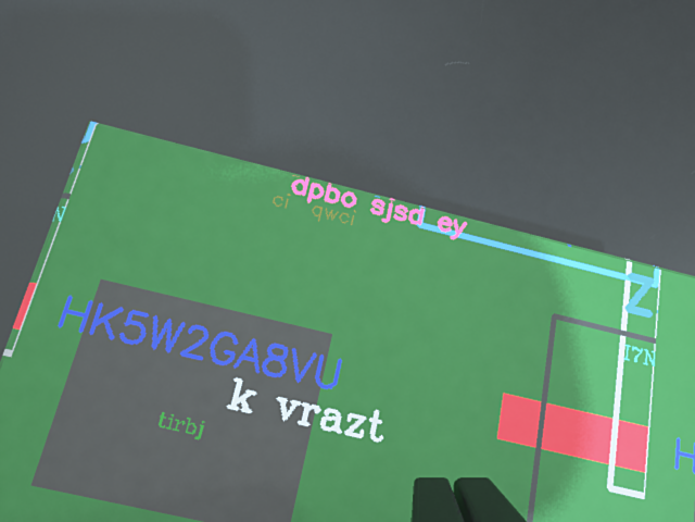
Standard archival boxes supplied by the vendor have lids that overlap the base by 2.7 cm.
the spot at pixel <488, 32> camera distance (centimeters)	19.8
